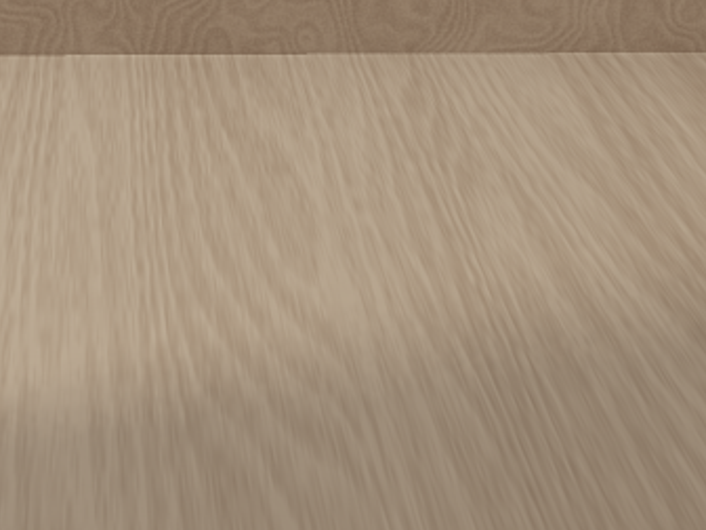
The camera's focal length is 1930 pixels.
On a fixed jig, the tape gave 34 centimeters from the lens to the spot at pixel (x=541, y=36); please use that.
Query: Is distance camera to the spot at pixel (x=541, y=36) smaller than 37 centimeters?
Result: yes
